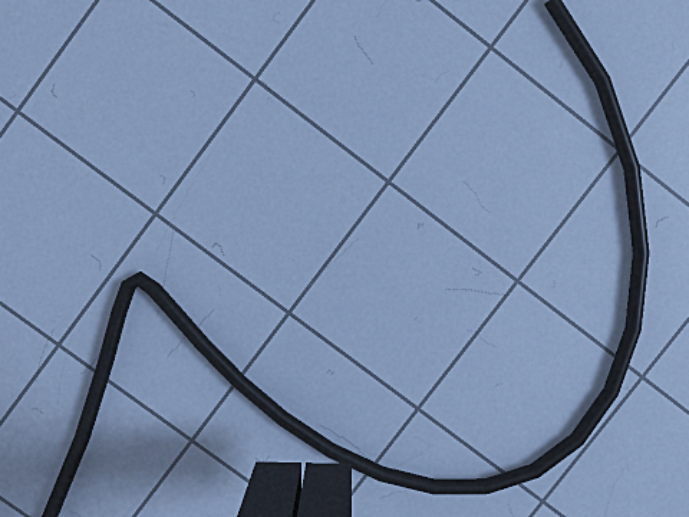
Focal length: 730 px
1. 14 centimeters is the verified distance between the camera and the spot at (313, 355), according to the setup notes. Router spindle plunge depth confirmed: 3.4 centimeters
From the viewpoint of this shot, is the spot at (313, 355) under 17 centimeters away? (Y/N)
Y
